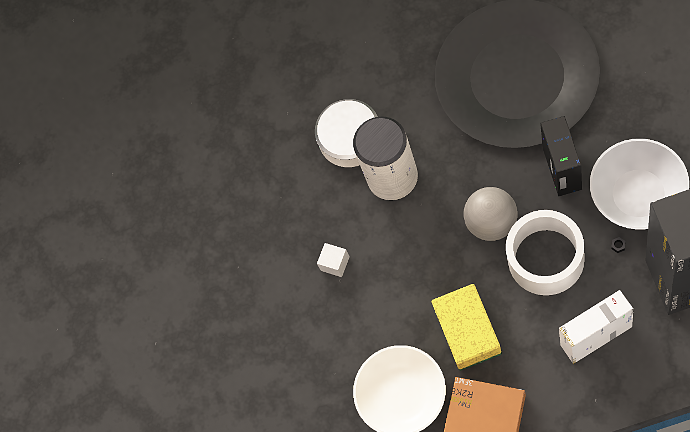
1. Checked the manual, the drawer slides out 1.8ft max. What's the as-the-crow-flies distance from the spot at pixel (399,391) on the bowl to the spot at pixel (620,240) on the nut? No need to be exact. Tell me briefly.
Somewhere around 1ft.
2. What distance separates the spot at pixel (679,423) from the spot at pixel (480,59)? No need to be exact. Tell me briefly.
Roughly 3ft.
